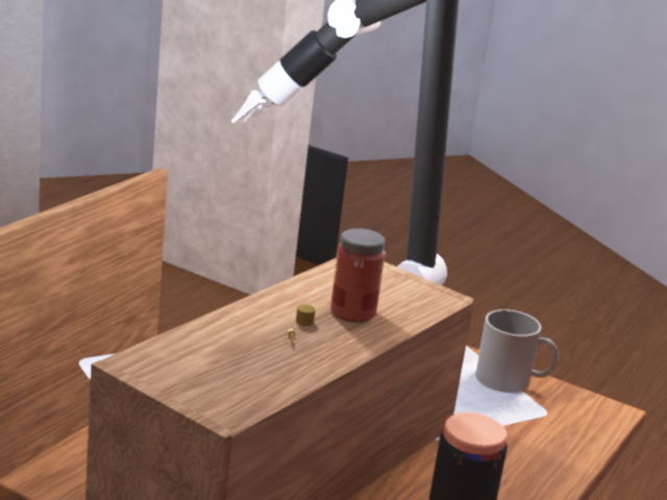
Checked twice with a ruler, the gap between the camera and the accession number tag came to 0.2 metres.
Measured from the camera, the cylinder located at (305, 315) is 1.61 metres away.
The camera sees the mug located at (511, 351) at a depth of 1.92 metres.
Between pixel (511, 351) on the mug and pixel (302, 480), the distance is 0.53 metres.
